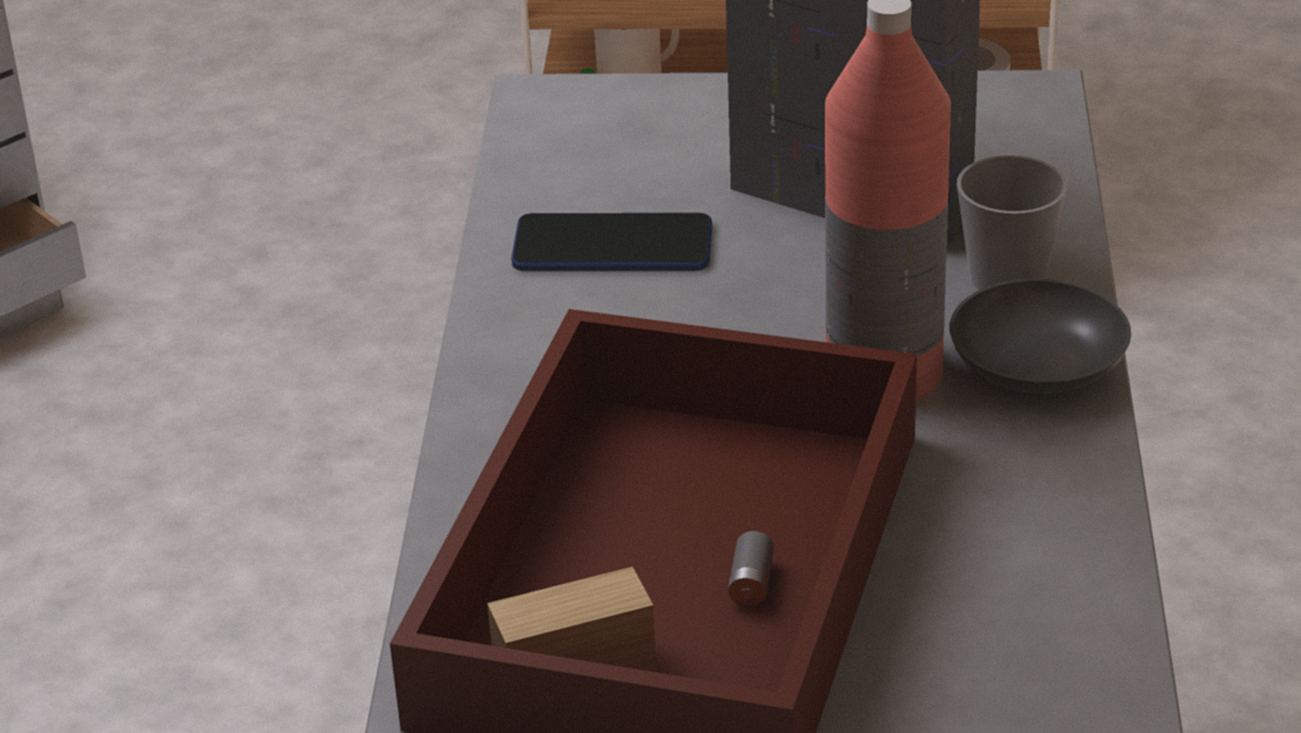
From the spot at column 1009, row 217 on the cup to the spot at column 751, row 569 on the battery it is 0.4 m.
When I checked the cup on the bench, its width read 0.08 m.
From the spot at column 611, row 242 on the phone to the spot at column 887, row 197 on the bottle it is 0.37 m.
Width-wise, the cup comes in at 0.08 m.
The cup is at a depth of 2.21 m.
